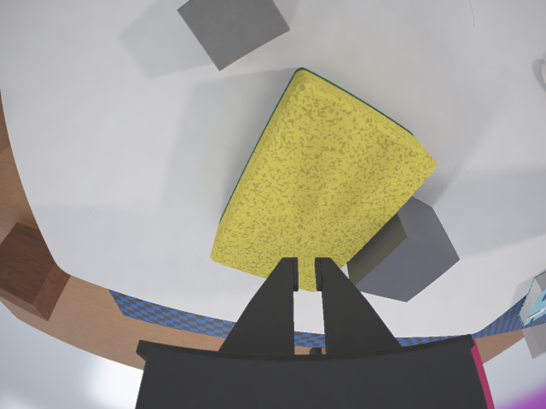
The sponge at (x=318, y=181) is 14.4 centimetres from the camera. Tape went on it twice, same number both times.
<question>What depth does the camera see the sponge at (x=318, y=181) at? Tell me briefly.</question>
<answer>It's 14.4 centimetres.</answer>
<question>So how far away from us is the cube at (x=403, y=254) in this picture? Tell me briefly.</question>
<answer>15.5 centimetres from the camera.</answer>
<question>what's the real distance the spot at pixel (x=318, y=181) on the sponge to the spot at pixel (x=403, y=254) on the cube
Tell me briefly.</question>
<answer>I get 7.4 centimetres.</answer>
